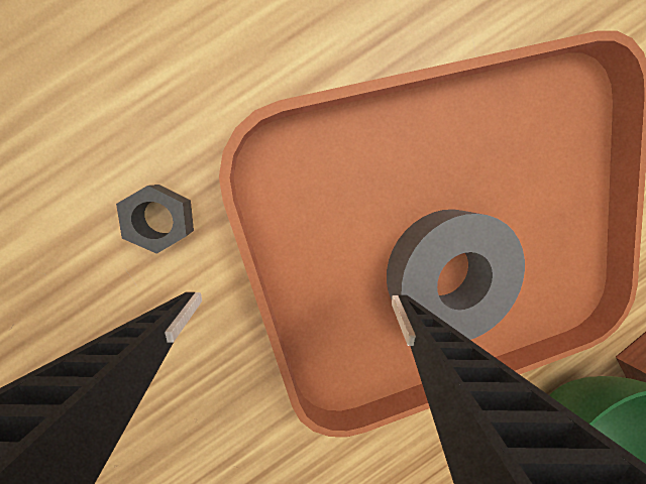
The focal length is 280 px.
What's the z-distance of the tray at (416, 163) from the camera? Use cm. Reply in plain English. Along the camera's viewing axis, the tray at (416, 163) is 14.8 cm out.
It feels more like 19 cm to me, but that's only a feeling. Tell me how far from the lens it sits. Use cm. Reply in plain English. The scene depth at the tray at (416, 163) is 14.8 cm.
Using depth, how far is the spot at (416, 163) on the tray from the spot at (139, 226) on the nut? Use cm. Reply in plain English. A straight line from the spot at (416, 163) on the tray to the spot at (139, 226) on the nut would be 13.6 cm long.
